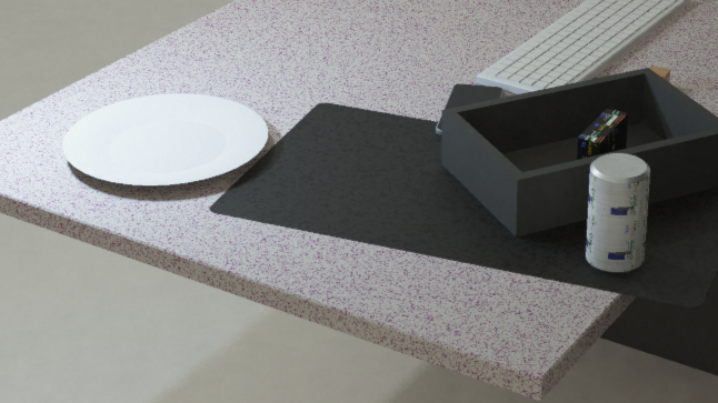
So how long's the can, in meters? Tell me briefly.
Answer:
Approximately 0.13 m.
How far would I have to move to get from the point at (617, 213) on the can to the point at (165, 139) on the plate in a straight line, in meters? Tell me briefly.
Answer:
roughly 0.64 m
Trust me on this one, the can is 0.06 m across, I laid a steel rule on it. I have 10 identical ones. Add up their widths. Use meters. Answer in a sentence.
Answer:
That comes to 0.6 m.
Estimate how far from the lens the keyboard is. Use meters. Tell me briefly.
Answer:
2.22 m.
